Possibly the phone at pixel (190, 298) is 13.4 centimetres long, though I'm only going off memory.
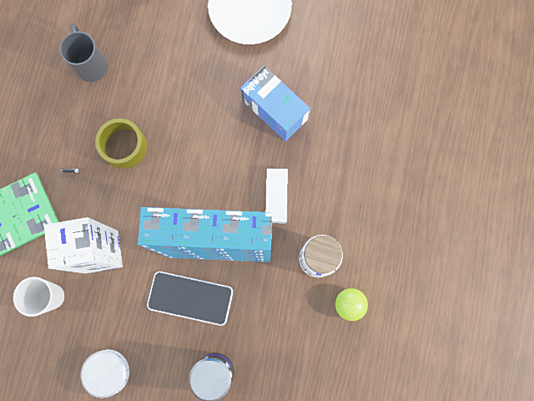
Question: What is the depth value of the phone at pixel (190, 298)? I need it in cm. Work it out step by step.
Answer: Actual size ≈ 15.5 cm
Opposite edges: (151, 289), (228, 306)
Size in pixels = √((228 − 151)² + (306 − 289)²) = 79 px
Focal length ≈ 570 px
Distance = focal length × actual size ÷ size in pixels = 570 × 15.5 ÷ 79 = 111.8 cm
